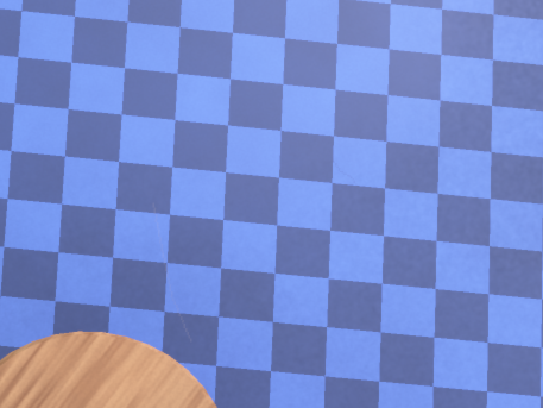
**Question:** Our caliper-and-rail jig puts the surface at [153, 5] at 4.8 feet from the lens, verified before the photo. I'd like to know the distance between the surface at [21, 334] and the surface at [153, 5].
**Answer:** 0.4 feet

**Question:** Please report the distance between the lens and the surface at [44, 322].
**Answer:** 4.6 feet

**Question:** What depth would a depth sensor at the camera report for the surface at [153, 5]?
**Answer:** 4.8 feet

